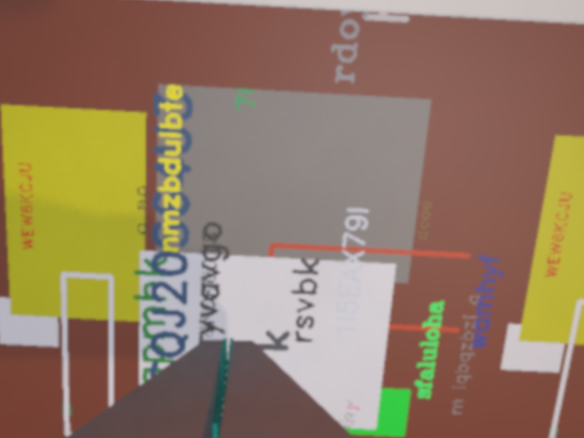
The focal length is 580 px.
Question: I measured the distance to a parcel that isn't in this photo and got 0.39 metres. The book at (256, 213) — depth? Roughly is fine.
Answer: 0.14 metres

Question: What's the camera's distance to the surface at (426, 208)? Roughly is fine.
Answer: 0.14 metres

